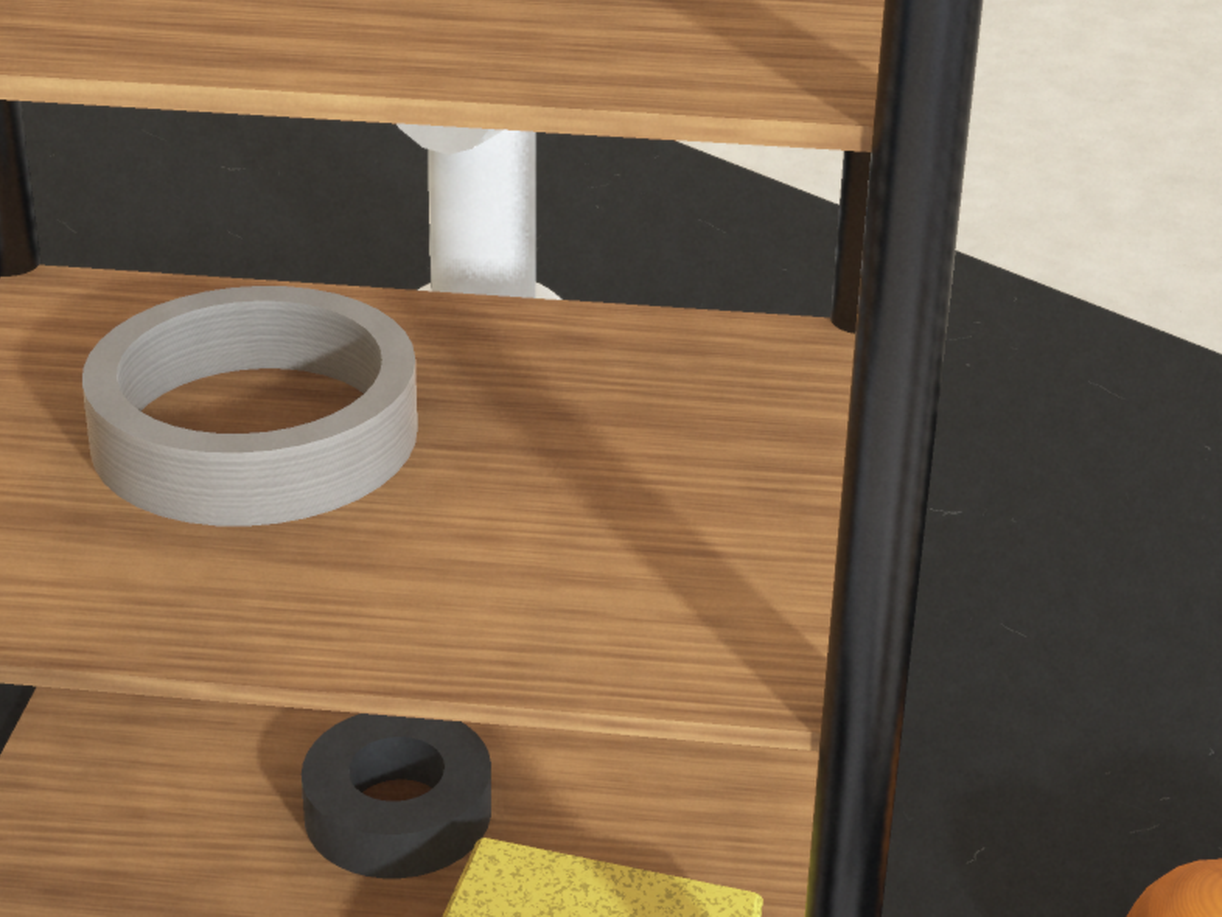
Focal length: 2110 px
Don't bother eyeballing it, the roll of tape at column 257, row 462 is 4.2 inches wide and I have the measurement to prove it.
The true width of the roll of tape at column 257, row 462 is 4.2 inches.
